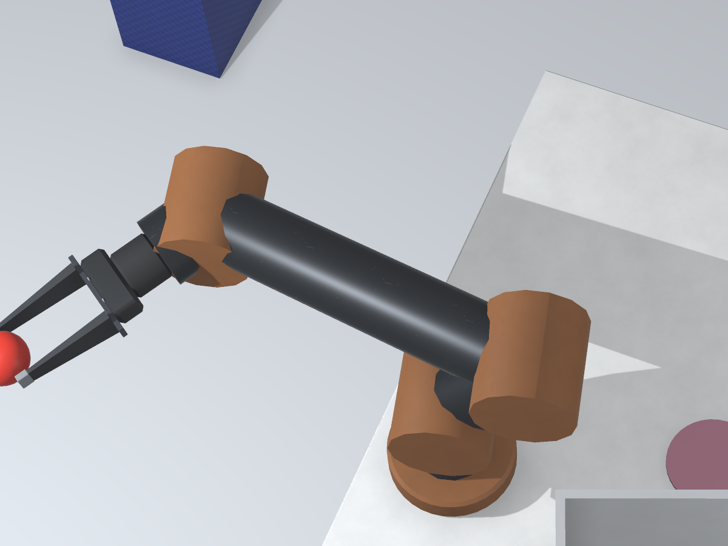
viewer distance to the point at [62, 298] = 2.67 meters
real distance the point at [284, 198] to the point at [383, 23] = 0.34 meters
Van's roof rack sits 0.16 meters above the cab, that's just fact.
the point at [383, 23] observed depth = 3.78 meters
